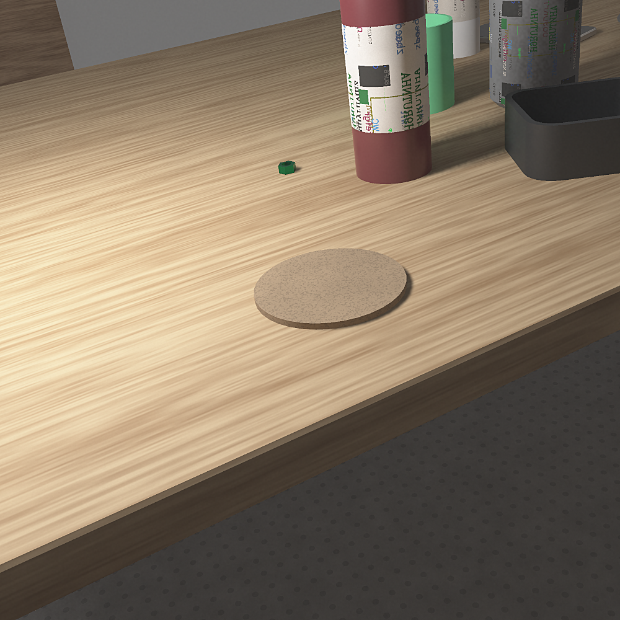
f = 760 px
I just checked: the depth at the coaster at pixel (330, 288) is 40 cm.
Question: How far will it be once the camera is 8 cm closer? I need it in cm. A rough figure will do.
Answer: 32 cm.

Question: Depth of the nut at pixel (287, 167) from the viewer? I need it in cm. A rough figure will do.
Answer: 56 cm.

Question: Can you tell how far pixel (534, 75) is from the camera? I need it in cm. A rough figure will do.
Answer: 60 cm.

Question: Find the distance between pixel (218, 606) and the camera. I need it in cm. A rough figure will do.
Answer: 128 cm.

